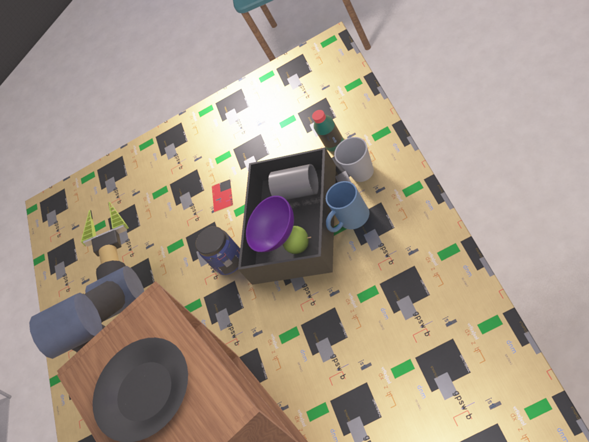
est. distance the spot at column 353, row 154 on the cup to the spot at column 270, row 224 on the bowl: 0.26 m
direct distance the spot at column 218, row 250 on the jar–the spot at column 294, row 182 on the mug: 0.23 m
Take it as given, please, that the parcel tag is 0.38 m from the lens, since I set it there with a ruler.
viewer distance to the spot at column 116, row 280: 1.88 m
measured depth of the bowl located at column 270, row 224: 1.9 m
